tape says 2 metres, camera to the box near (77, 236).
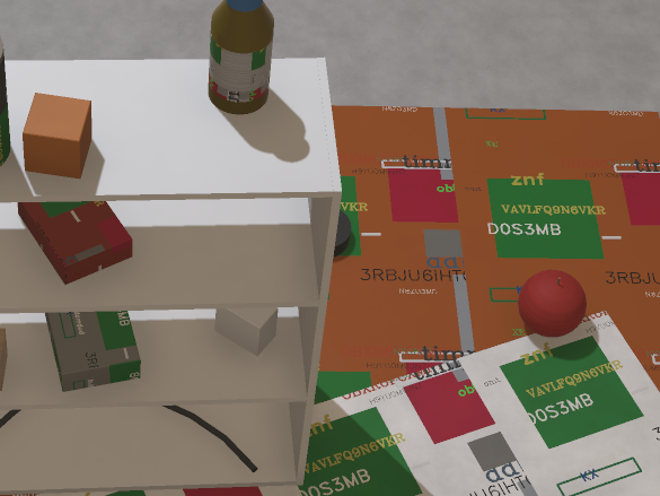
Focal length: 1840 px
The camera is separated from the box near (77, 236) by 2 metres.
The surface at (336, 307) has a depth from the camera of 2.49 metres.
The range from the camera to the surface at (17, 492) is 2.26 metres.
